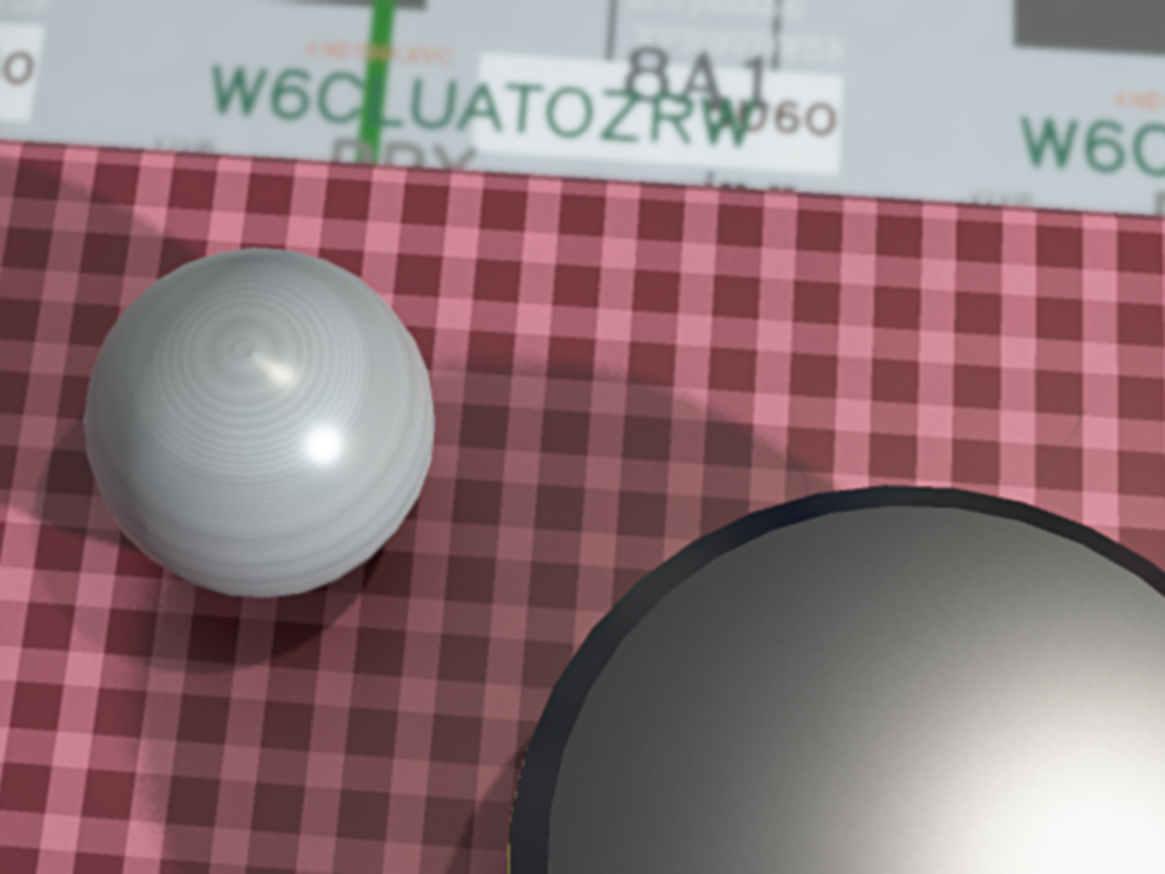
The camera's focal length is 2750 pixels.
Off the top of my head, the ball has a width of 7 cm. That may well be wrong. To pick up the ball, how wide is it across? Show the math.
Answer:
Distance from the camera ≈ 30.7 cm
Endpoints: (136, 544), (381, 299)
Size in pixels = √((381 − 136)² + (544 − 299)²) = 346 px
Real size = distance from the camera × size in pixels / focal length = 30.7 × 346 / 2750 = 3.9 cm
